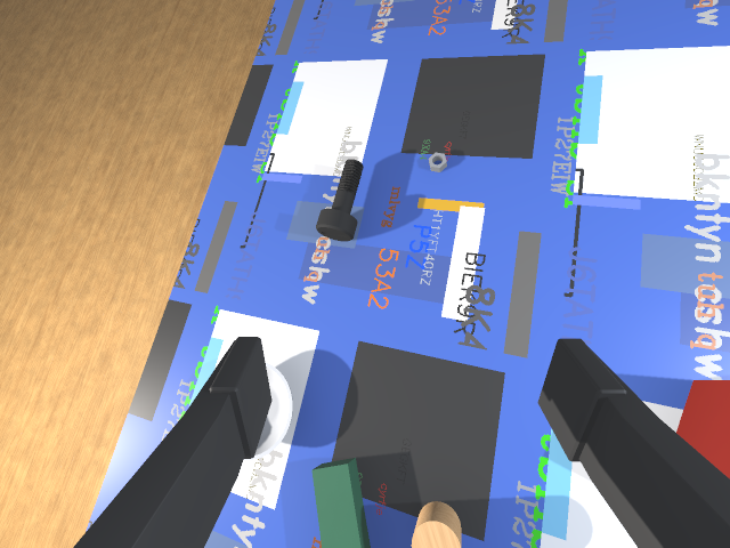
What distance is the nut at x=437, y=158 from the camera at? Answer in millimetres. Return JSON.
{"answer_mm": 348}
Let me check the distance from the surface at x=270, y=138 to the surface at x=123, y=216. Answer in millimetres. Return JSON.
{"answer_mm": 1354}
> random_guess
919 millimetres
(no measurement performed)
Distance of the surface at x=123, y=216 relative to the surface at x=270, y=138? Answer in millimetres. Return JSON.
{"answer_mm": 1354}
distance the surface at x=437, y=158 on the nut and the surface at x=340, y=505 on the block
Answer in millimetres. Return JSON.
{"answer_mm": 318}
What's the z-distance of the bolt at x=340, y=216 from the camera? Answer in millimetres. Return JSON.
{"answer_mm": 322}
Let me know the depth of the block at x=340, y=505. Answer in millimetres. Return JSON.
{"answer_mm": 266}
